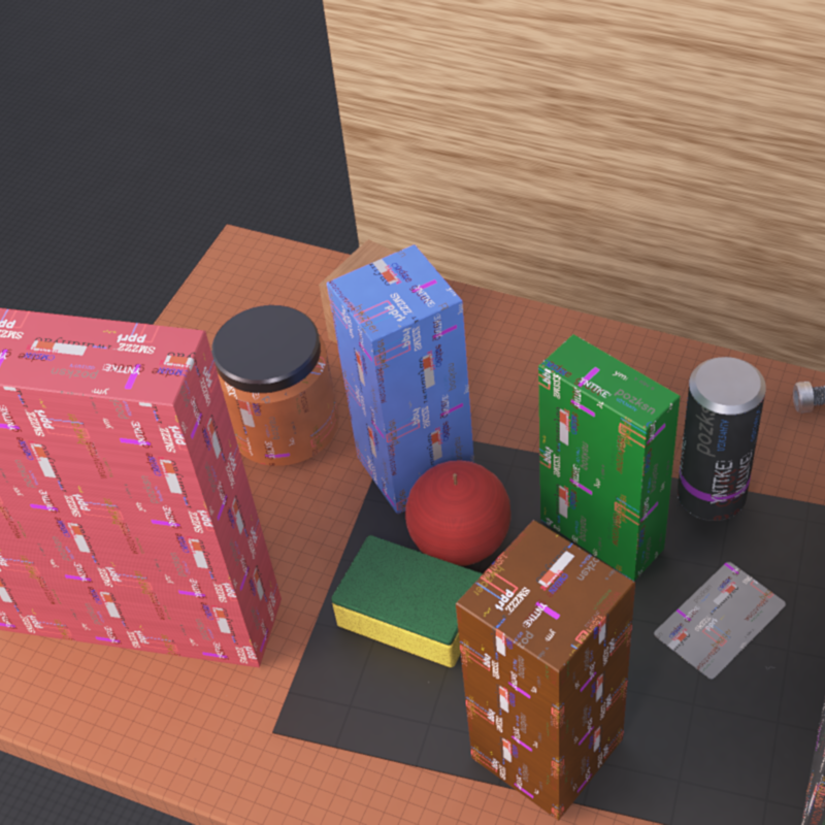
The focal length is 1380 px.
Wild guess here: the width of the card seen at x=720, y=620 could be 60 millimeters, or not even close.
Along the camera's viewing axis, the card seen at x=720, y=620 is 989 millimeters out.
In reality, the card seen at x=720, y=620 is 53 millimeters wide.
